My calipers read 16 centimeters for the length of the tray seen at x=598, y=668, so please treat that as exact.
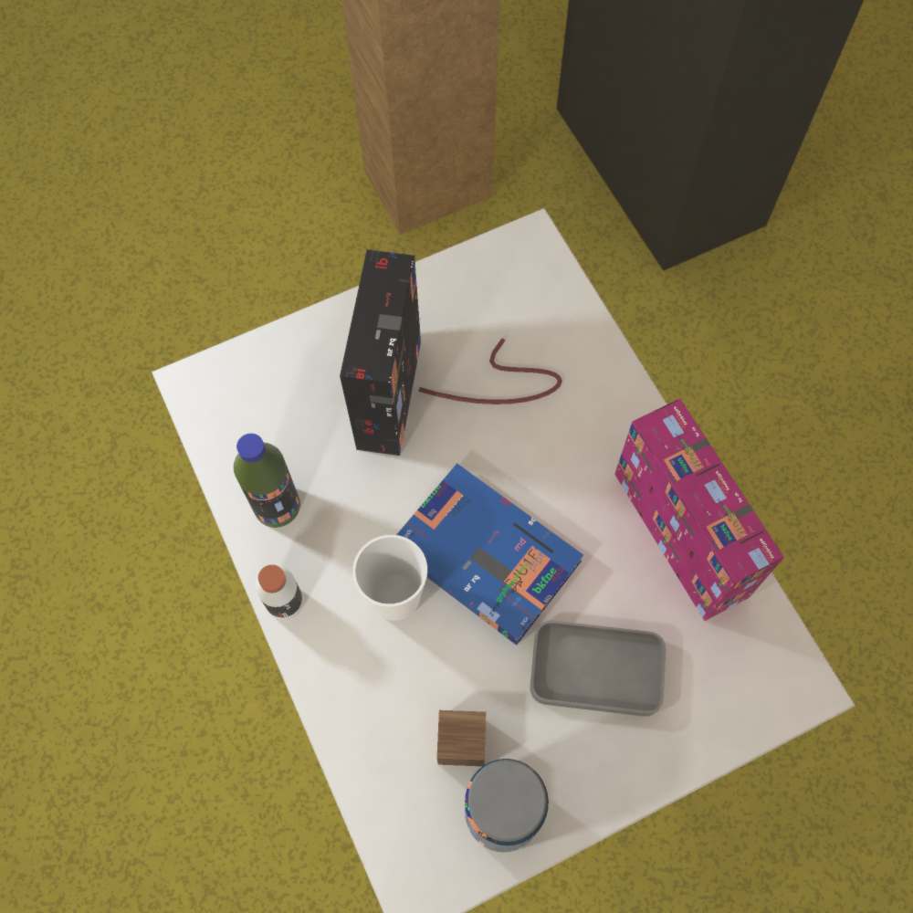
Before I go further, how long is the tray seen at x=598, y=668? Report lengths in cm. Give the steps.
Actual size = 16.0 cm (from the question)
So the length is 16.0 cm.
